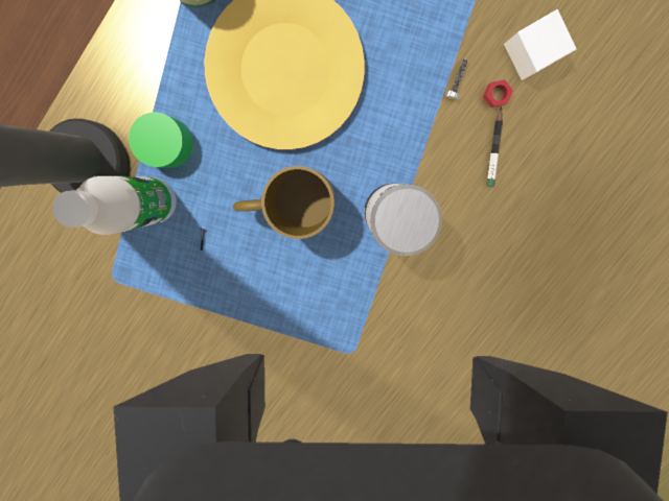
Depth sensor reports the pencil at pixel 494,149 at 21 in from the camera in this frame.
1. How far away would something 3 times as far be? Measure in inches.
63
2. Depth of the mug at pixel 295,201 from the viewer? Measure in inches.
21.6
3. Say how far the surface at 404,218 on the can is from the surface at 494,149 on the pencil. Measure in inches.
7
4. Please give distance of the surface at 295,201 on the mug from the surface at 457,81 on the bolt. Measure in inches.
8.9
